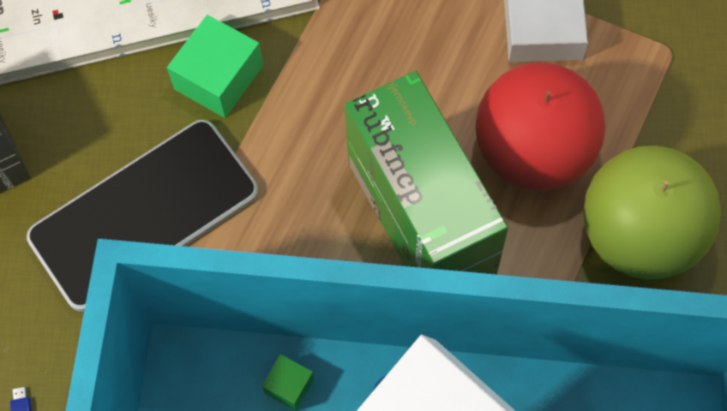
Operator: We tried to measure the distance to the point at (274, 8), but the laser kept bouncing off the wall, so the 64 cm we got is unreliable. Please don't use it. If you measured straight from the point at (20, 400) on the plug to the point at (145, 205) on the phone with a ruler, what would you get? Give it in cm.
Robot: 14.5
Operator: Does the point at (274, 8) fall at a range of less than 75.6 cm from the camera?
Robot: No.
